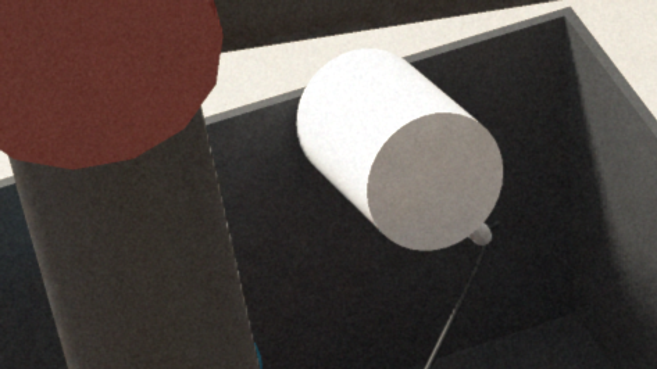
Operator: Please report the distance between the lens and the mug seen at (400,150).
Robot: 154 centimetres
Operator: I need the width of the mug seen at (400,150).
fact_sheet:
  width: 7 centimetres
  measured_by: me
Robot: 7 centimetres
